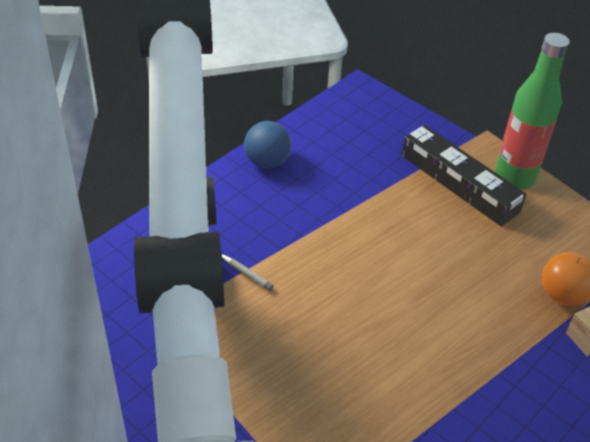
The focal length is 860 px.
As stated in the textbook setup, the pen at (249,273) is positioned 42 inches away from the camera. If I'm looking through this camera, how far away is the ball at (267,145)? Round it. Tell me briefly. Relative to the camera, the ball at (267,145) sits at a depth of 46 inches.
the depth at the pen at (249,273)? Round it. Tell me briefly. The pen at (249,273) is at a depth of 42 inches.
